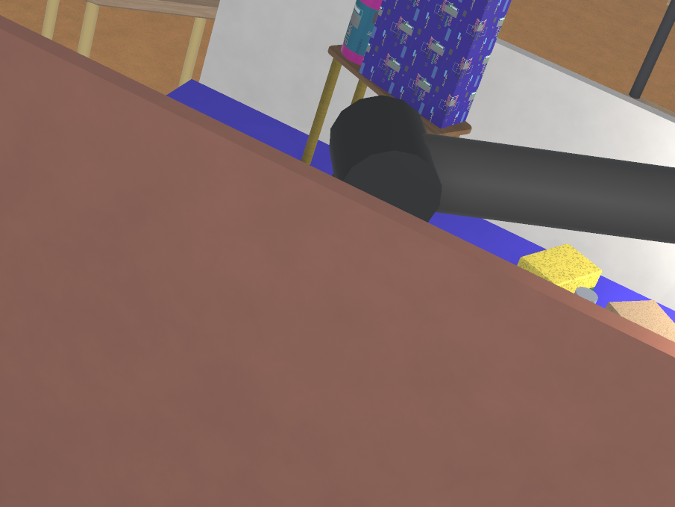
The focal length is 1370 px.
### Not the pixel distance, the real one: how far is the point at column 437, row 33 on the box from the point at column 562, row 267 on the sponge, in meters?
0.4 m

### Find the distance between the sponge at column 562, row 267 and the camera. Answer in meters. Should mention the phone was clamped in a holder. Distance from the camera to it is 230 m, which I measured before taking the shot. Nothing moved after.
230 m can't be right. It looks like about 2.01 m.

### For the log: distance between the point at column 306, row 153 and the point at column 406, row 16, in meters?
0.31 m

